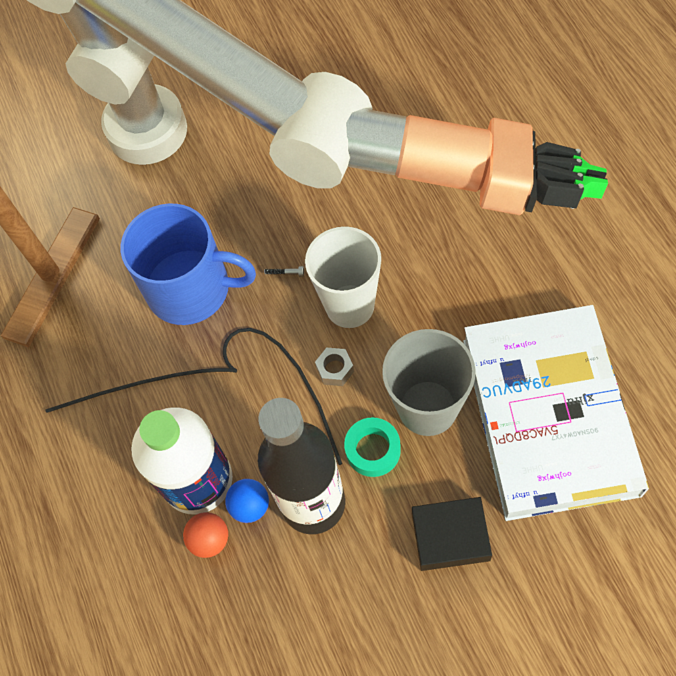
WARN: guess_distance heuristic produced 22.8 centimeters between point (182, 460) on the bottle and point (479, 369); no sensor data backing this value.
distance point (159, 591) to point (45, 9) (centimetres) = 53.2
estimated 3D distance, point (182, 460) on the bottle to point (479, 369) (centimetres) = 28.8
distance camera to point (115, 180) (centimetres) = 103.7
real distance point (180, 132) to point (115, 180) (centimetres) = 8.9
